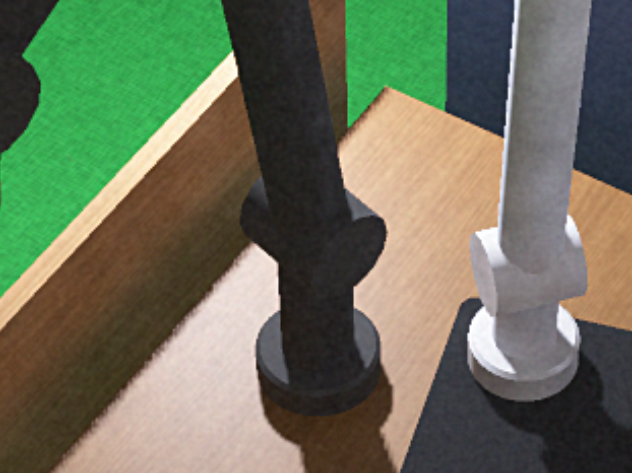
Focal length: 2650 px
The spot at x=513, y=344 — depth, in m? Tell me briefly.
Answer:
Roughly 2.17 m from the viewpoint.
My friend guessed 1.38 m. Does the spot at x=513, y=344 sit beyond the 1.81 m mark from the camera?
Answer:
Yes
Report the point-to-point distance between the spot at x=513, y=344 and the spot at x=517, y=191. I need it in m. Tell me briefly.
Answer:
About 0.19 m, straight-line.
